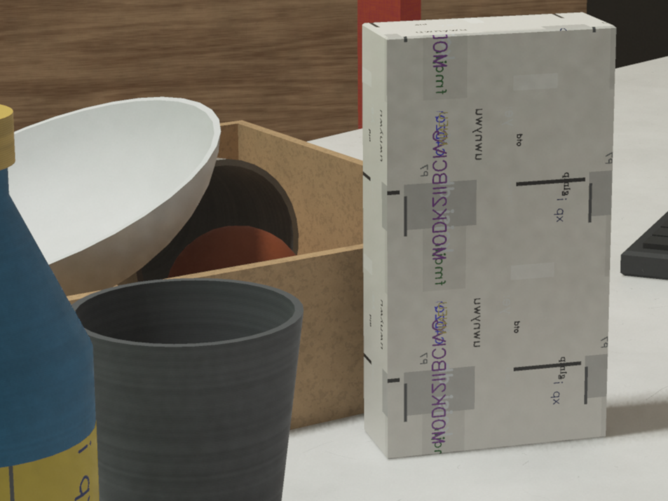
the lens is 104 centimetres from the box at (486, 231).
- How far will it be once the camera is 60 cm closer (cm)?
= 44
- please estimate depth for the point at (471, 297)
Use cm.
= 104.7
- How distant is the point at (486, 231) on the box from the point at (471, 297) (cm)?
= 3.3
